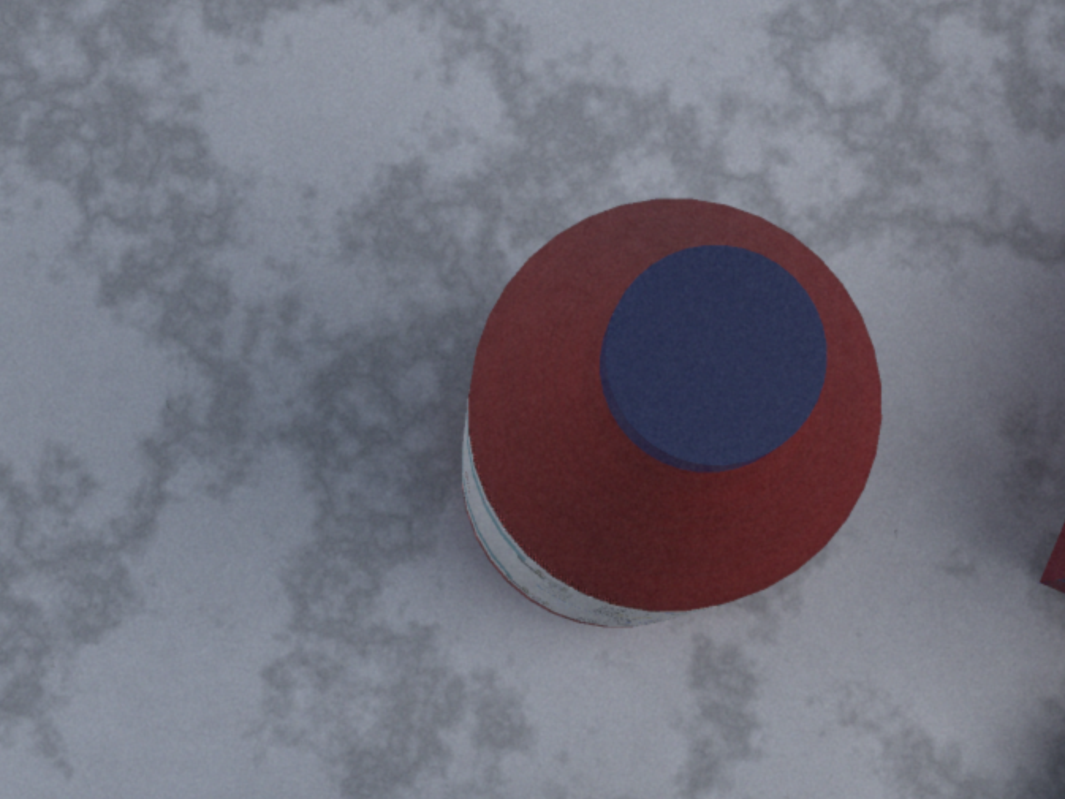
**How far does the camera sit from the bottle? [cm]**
It's 37cm away.

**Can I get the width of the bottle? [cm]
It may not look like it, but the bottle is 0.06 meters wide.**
6cm

